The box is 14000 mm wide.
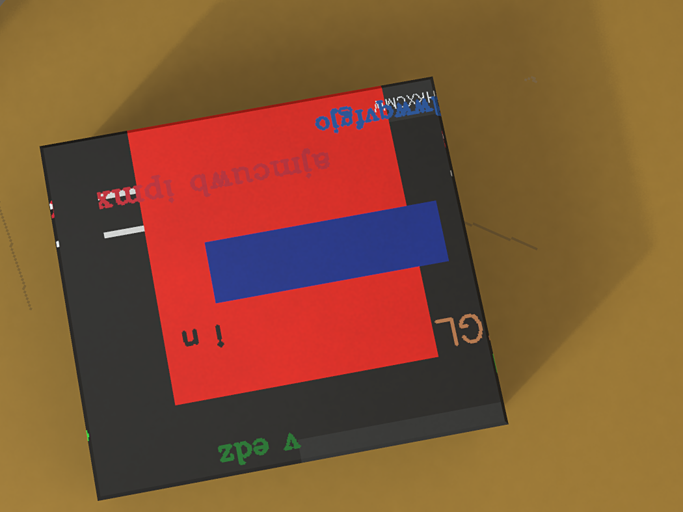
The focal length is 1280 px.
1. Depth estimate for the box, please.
Around 263 mm.
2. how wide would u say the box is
About 84 mm, going by the photo. Is 14000 mm a typo?
